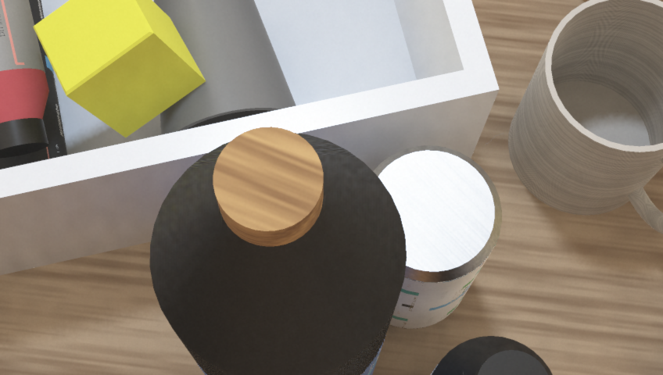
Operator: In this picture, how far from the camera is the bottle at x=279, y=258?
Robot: 30.5cm, roughly.
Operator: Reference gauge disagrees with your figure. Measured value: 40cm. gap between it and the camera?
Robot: That's 40cm.
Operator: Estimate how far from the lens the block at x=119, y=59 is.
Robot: 65.6cm.
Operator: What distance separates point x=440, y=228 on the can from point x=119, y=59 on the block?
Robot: It comes to 22.5cm.
